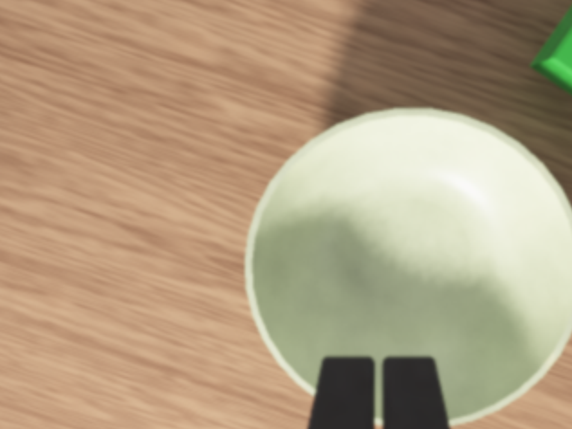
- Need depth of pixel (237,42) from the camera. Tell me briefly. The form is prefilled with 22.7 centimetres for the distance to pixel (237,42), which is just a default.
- Looks like 25.3 centimetres.
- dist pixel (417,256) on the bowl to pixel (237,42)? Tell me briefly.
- Close to 13.6 centimetres.
